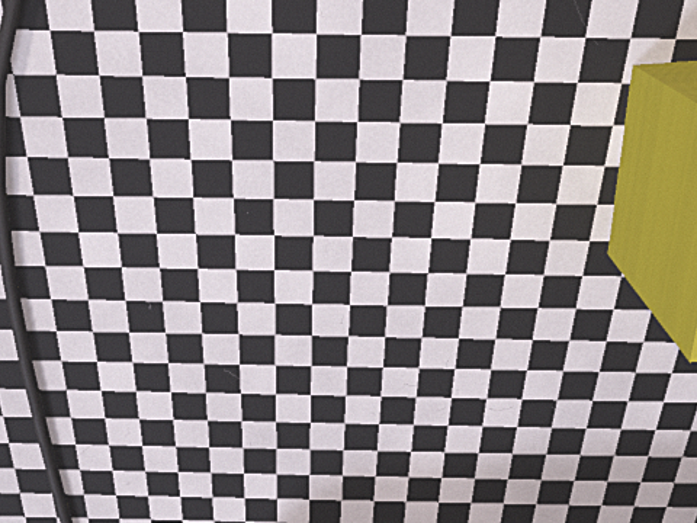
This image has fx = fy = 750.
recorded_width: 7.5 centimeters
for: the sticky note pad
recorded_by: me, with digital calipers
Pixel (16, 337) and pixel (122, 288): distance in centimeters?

3.6 centimeters

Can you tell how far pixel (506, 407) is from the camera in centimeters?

23.7 centimeters

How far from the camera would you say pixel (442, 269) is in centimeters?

21.4 centimeters

